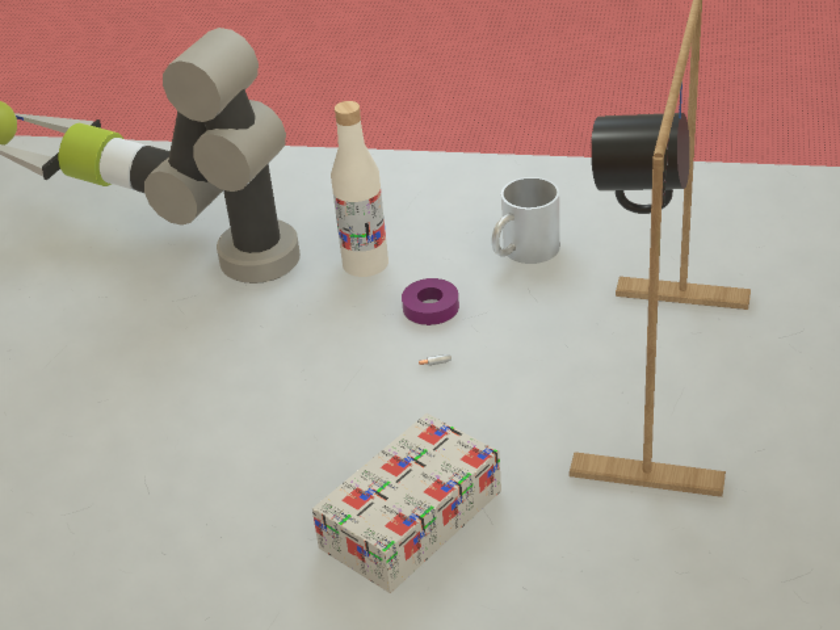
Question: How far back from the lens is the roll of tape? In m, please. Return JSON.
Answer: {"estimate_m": 1.72}

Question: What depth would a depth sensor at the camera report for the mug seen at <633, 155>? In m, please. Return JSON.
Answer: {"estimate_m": 1.43}

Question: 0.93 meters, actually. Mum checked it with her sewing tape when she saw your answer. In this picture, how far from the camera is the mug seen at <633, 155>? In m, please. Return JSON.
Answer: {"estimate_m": 0.93}

